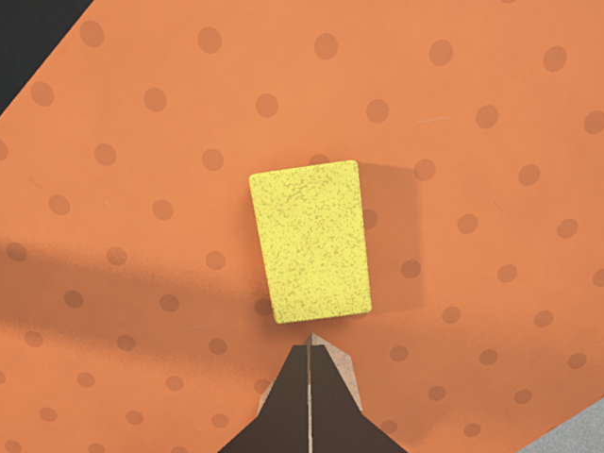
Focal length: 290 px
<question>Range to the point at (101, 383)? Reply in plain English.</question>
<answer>26.6 centimetres, roughly.</answer>
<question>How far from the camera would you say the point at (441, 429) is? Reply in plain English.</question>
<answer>27.4 centimetres from the camera.</answer>
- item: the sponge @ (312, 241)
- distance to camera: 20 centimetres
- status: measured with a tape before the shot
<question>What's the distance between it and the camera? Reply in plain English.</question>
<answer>The stated value is 20 centimetres.</answer>
